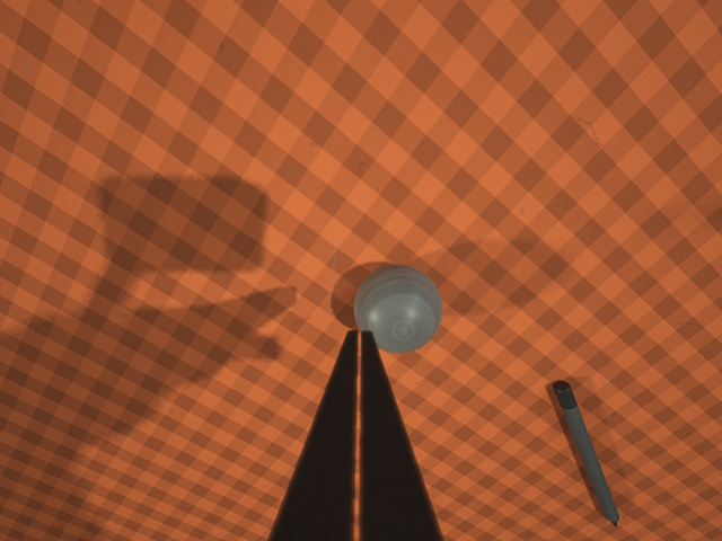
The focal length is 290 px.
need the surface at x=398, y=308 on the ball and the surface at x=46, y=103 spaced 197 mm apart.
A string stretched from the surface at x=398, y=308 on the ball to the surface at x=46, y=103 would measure 172 mm.
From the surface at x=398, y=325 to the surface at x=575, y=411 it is 136 mm.
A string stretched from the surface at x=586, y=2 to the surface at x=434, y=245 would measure 108 mm.
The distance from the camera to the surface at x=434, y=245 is 142 mm.
